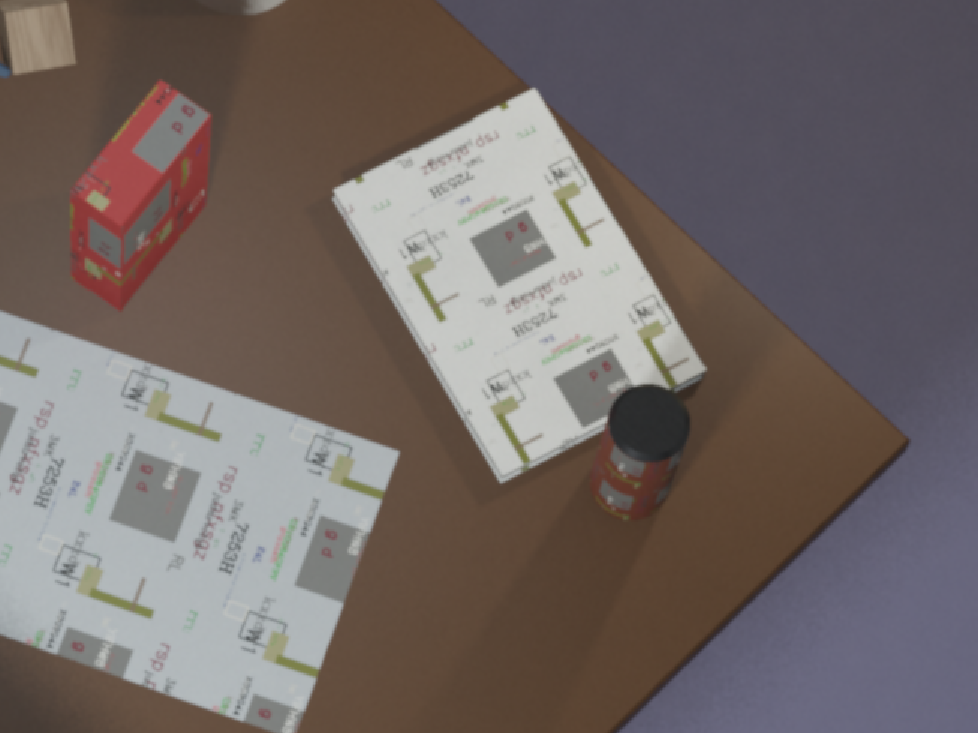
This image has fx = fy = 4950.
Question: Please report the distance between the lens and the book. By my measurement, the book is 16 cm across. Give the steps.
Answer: Actual size = 16.0 cm, as given
Edges: (418, 343), (617, 225)
Size in pixels = √((617 − 418)² + (343 − 225)²) = 231 px
Distance = focal length × actual size ÷ size in pixels = 4950 × 16.0 ÷ 231 = 342.9 cm
